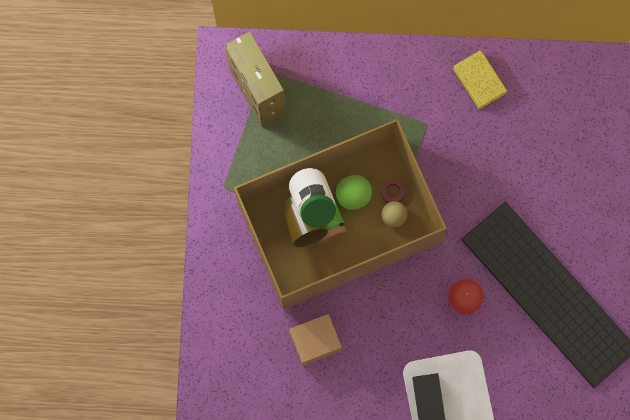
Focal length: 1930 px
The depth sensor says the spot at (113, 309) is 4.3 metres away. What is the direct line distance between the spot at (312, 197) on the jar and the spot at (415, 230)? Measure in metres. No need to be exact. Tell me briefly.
It comes to 0.3 metres.
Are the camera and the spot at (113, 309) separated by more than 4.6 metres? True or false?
False.
